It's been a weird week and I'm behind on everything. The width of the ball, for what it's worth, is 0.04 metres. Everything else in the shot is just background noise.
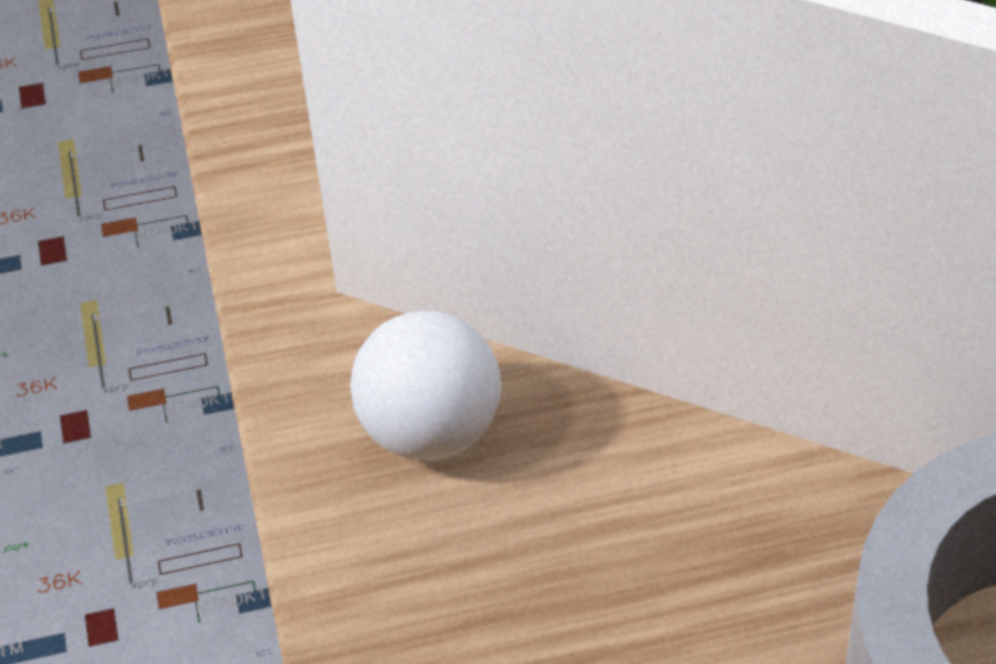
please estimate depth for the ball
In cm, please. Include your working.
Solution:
True span ≈ 4.0 cm (your figure)
Edge pixels: (372, 438), (479, 332)
Span in pixels = √((479 − 372)² + (438 − 332)²) = 151 px
Focal length ≈ 2260 px
Depth = focal length × true span ÷ span in pixels = 2260 × 4.0 ÷ 151 = 59.9 cm
